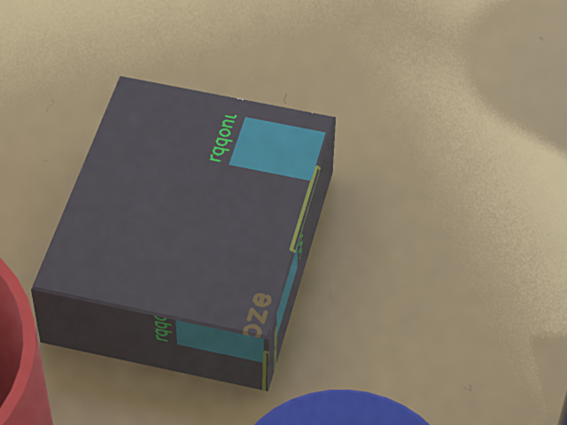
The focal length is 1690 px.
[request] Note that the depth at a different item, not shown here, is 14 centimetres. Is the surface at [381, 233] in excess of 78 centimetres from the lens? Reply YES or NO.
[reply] NO
